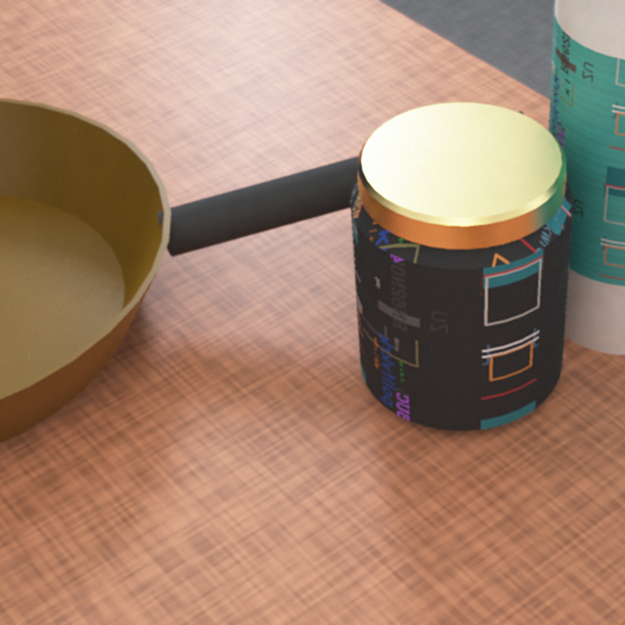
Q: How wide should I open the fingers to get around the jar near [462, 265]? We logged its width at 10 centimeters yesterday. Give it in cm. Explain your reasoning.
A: Real size ≈ 10.0 cm (as stated)
No estimate is needed, so the answer is 10.0 cm.
